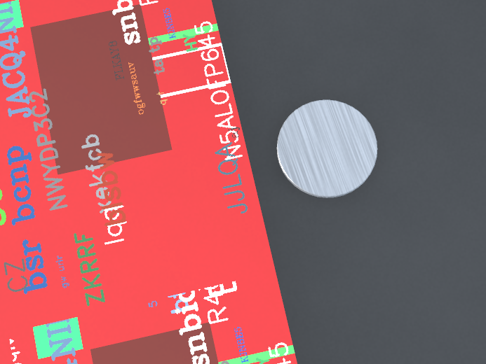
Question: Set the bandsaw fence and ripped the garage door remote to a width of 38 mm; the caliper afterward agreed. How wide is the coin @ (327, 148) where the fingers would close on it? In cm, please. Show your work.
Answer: Depth ≈ 22.8 cm
Endpoints: (277, 148), (376, 148)
Apparent size = 376 - 277 = 99 px
Focal length ≈ 890 px
Physical size = depth · apparent size / focal length = 22.8 · 99 / 890 = 2.5 cm
